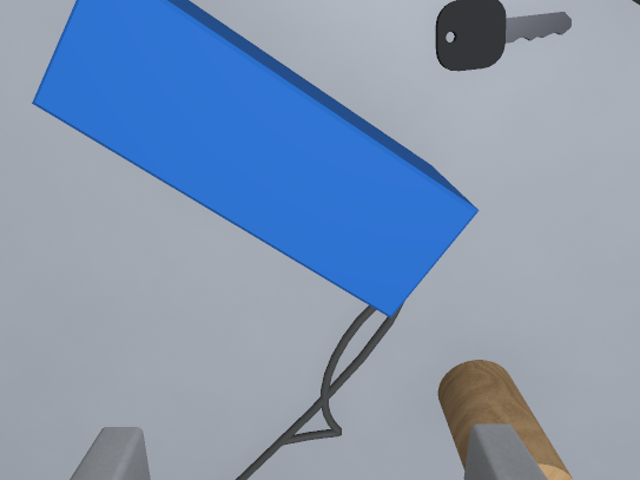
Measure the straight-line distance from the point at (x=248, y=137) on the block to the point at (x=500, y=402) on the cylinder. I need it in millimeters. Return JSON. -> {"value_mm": 159}
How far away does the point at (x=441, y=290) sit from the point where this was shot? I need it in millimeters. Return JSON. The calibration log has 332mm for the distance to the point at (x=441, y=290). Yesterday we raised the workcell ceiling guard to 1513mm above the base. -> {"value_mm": 332}
